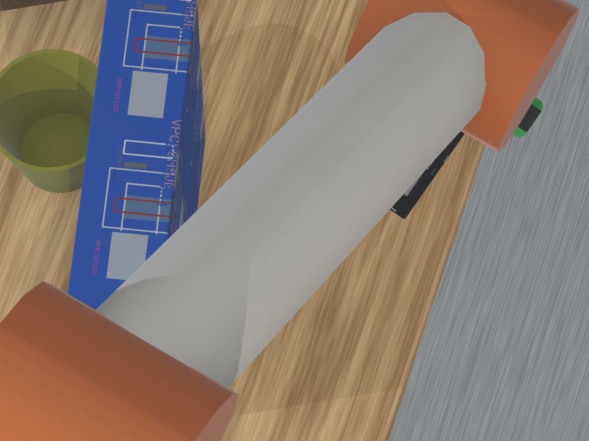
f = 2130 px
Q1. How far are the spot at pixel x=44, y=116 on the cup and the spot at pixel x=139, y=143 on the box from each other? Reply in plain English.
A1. Straight line: 307 millimeters.

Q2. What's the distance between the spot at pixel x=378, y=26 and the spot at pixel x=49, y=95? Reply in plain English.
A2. That's roughly 548 millimeters.

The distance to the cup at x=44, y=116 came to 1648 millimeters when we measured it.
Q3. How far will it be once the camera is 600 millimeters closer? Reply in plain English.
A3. That would be 1048 millimeters.

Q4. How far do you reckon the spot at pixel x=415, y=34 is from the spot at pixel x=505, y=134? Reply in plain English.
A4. I get 80 millimeters.

